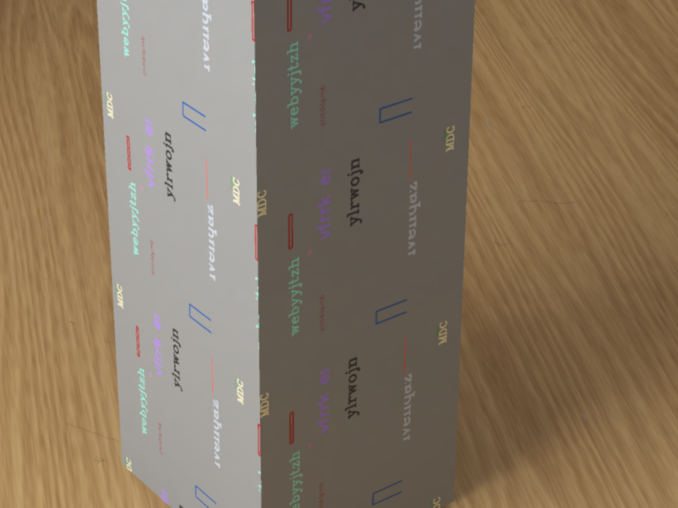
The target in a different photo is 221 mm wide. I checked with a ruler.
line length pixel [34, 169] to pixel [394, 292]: 273 mm
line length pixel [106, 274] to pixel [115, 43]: 190 mm
